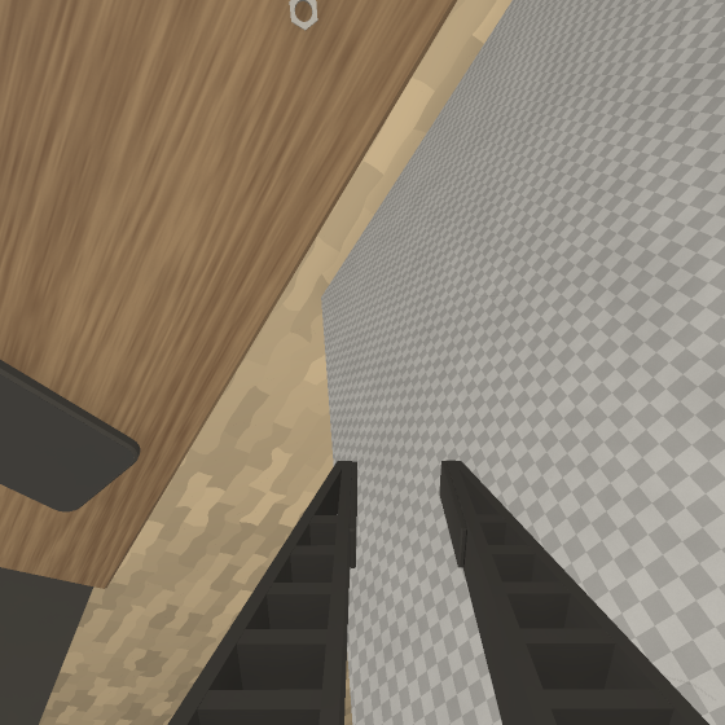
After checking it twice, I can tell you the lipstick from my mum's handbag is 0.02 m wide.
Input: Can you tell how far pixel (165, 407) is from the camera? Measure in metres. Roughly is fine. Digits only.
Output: 0.26
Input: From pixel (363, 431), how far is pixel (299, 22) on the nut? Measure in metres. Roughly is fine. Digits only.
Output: 0.48
